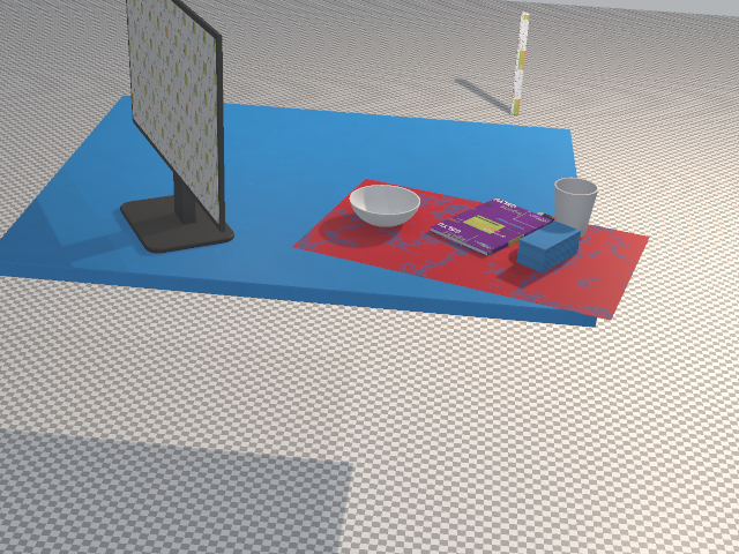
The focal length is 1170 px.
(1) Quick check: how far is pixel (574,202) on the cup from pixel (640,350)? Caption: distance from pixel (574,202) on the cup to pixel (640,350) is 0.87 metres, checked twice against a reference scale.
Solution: 0.87 metres
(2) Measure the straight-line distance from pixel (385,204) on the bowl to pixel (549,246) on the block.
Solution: Around 0.28 metres
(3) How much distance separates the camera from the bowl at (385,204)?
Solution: Around 1.76 metres
